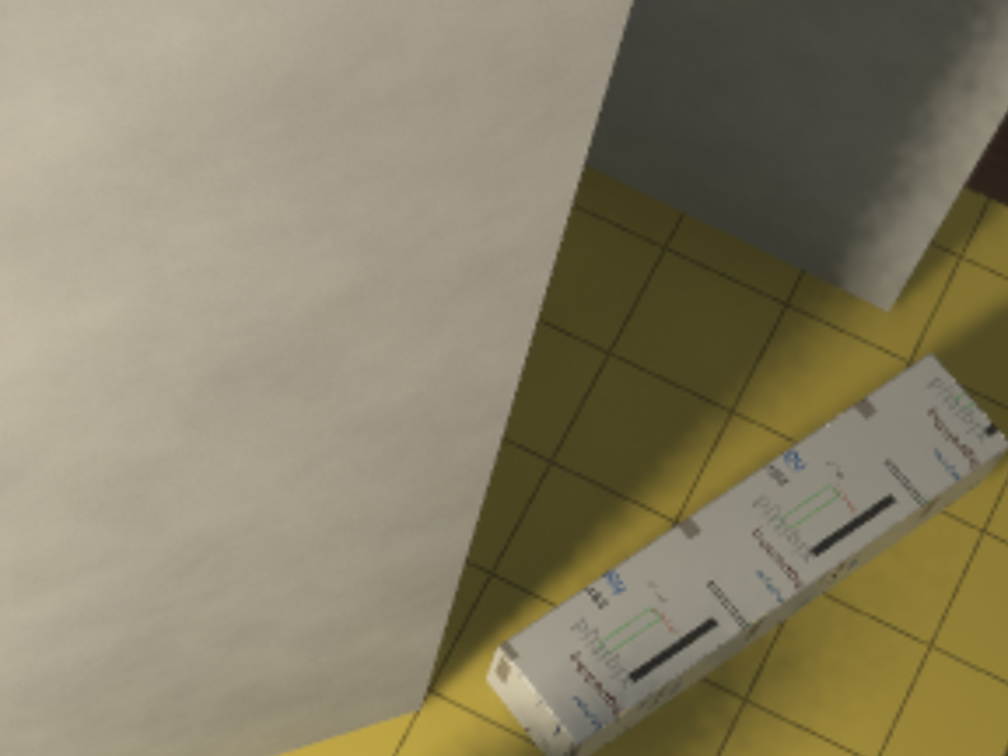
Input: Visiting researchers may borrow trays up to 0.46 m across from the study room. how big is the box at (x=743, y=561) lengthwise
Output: 0.204 m or so.
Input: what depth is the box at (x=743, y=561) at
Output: Around 0.875 m.
